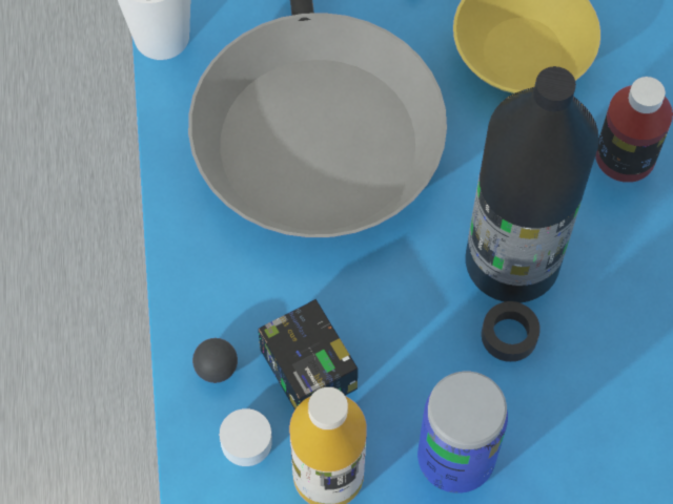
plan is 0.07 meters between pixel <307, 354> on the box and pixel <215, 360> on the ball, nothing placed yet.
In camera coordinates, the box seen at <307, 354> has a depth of 1.37 meters.
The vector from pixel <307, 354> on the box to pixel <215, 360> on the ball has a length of 0.08 meters.
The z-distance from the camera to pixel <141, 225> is 2.33 meters.
